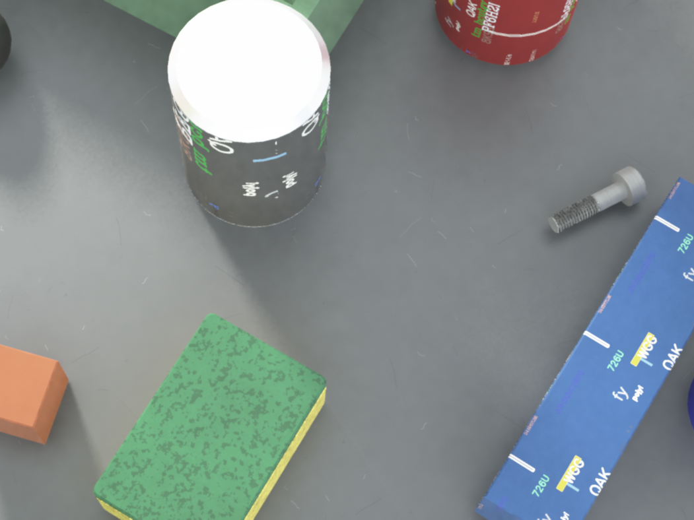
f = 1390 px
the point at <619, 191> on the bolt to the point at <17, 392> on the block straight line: 318 millimetres
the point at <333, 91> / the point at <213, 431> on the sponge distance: 208 millimetres
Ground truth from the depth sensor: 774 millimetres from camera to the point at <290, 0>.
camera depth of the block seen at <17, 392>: 657 millimetres
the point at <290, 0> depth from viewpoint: 774 millimetres
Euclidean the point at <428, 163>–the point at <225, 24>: 154 millimetres
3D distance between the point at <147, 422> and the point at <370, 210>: 169 millimetres
